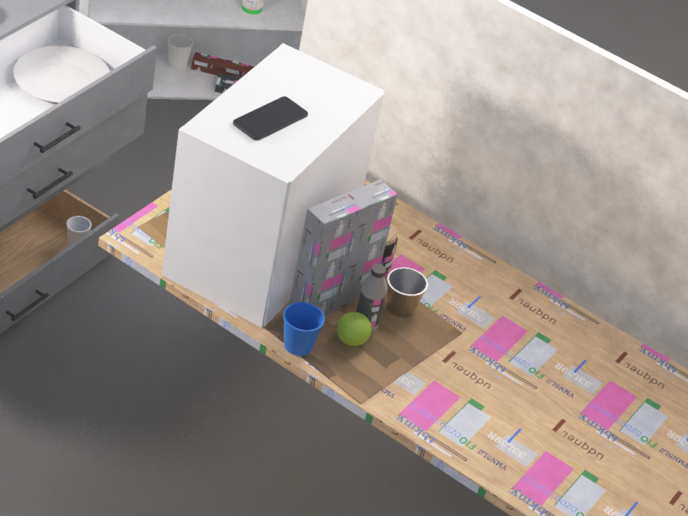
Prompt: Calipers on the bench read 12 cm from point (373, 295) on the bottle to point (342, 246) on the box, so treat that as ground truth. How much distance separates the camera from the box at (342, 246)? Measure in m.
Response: 3.15

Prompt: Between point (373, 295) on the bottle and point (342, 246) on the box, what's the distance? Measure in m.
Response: 0.12

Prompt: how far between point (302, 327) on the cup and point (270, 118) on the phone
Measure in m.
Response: 0.43

